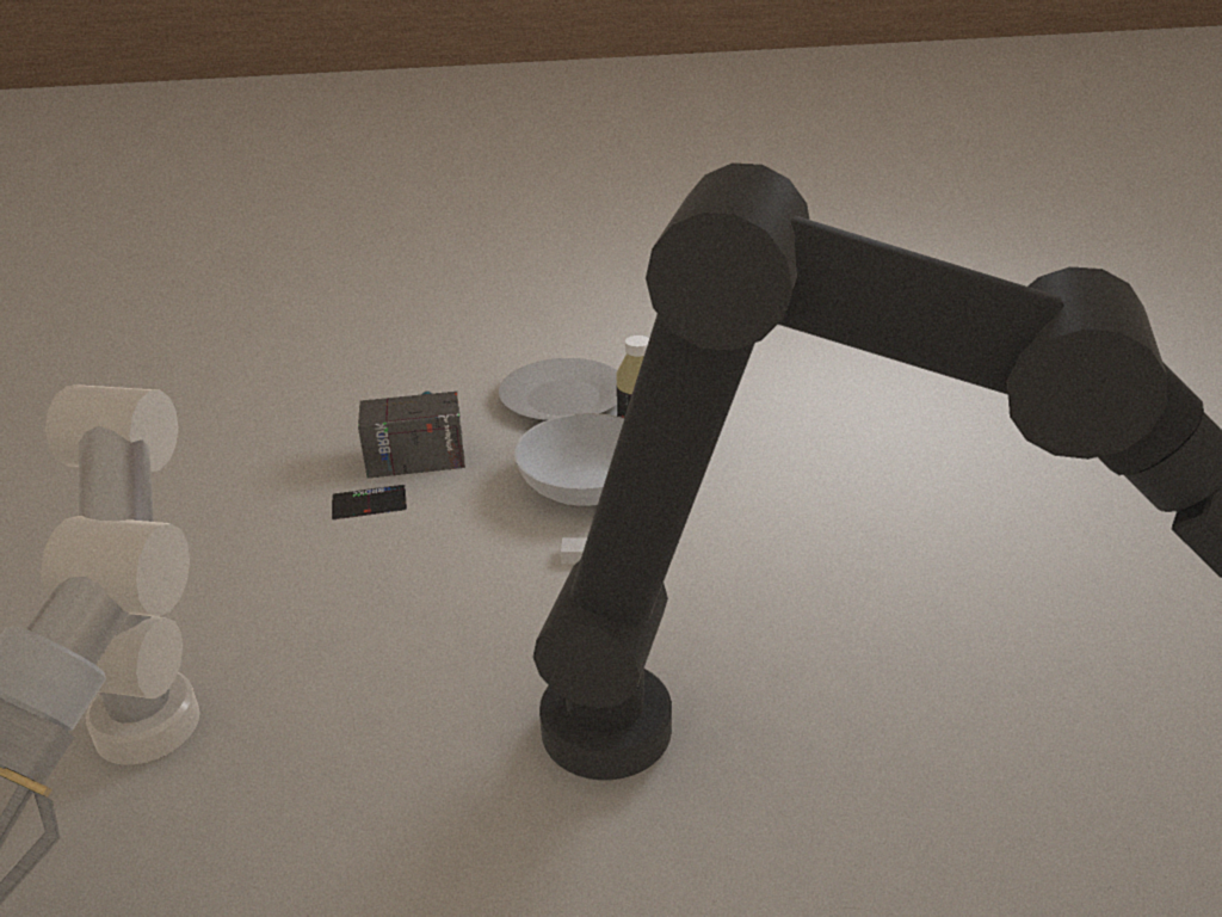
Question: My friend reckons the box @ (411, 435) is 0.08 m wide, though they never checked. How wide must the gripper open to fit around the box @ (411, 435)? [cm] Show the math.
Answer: Distance: about 125.0 cm
Edge pixels: (360, 439), (461, 429)
Size in the image = sqrt((461 - 360)^2 + (439 - 429)^2) = 101 px
Focal length: about 1050 px
Physical size = distance * size in the image / focal length = 125.0 * 101 / 1050 = 12.0 cm
